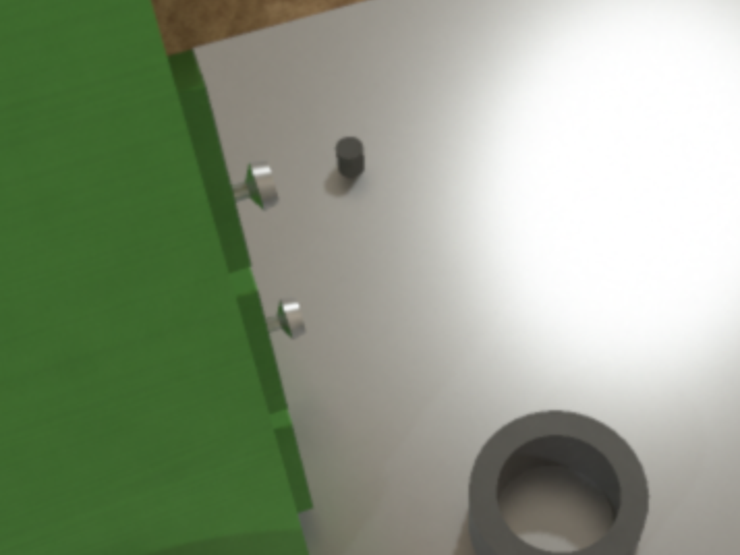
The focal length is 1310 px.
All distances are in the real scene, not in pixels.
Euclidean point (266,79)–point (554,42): 232 mm.
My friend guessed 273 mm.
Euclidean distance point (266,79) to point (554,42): 232 mm.
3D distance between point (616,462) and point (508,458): 66 mm.
